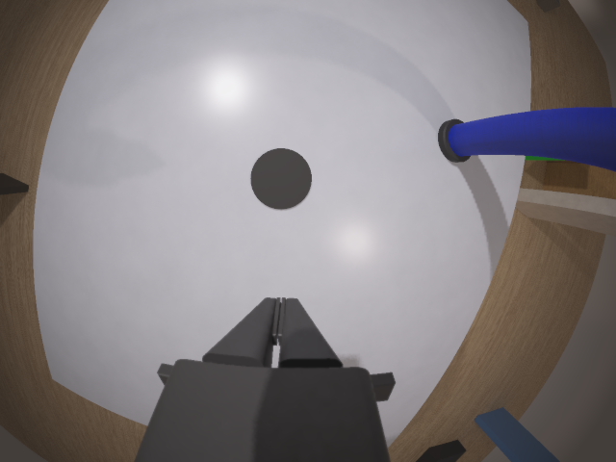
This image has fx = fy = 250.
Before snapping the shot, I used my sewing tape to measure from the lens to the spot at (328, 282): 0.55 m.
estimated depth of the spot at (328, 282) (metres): 0.55
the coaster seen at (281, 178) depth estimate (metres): 0.49
